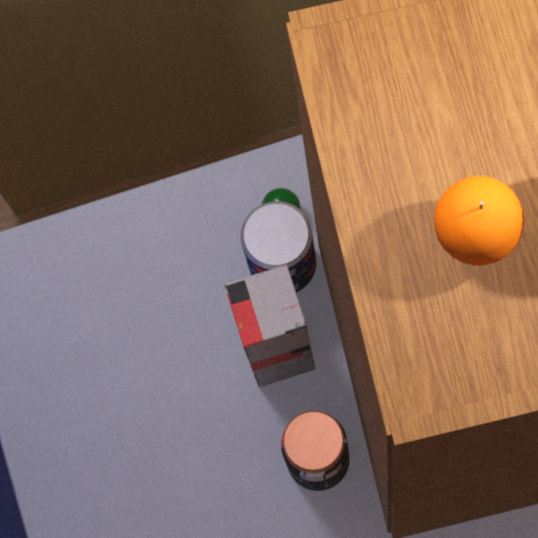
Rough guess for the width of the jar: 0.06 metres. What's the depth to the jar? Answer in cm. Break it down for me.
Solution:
True span ≈ 6.4 cm
Edges: (285, 460), (347, 440)
Apparent span = √((347 − 285)² + (460 − 440)²) = 65 px
Focal length ≈ 1590 px
Depth = focal length × true span ÷ apparent span = 1590 × 6.4 ÷ 65 = 156.6 cm
